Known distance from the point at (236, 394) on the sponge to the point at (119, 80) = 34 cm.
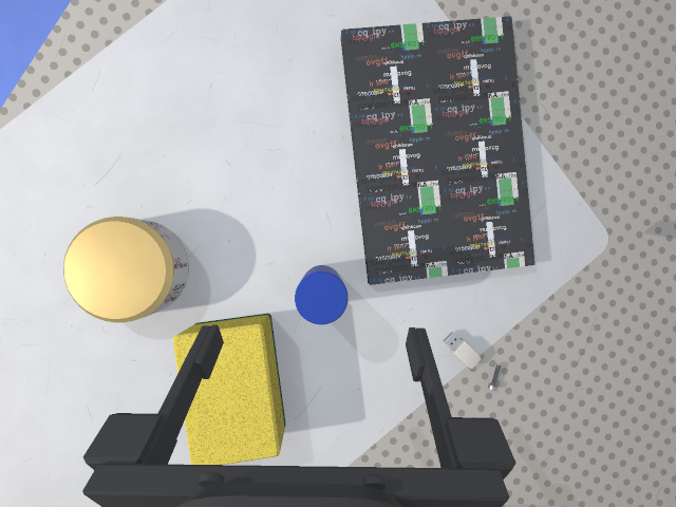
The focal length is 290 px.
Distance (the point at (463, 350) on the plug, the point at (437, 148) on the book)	22 cm
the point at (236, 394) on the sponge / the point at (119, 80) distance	34 cm
